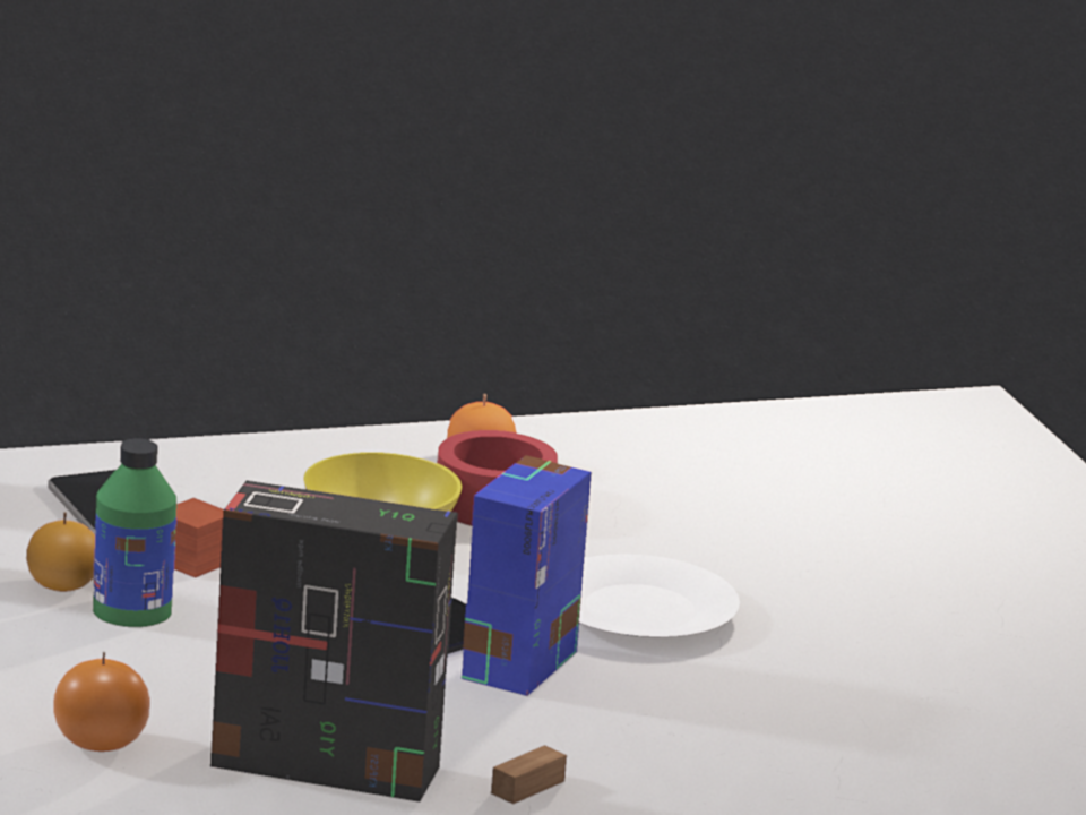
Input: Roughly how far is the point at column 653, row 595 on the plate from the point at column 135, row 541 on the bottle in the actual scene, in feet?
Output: about 1.4 ft
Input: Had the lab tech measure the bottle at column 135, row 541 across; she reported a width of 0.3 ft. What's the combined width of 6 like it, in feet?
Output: 1.8 ft
